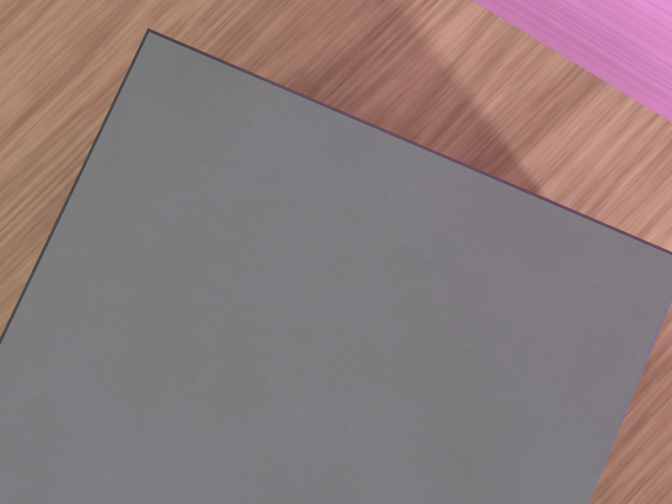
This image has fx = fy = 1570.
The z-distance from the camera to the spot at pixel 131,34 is 38 centimetres.
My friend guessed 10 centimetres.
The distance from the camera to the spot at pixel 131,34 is 38 centimetres.
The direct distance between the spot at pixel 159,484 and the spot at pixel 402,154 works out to 8 centimetres.
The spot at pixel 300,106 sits 30 centimetres from the camera.
